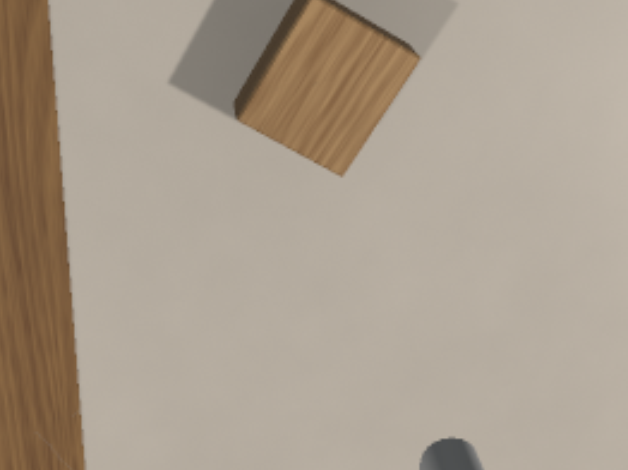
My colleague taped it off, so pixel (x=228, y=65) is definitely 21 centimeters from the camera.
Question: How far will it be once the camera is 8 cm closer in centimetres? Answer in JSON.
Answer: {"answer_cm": 13}

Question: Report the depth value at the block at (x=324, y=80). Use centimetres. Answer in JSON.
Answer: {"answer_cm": 19.9}

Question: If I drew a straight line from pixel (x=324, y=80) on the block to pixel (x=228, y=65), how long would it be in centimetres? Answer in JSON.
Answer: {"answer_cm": 2.5}

